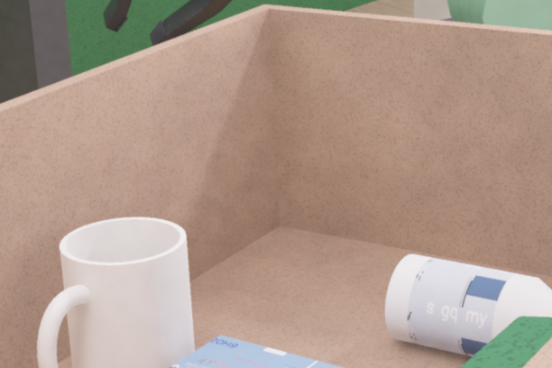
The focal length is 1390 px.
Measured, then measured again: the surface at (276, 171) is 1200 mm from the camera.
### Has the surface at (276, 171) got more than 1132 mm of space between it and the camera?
yes

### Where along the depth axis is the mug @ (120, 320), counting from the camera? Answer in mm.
about 873 mm

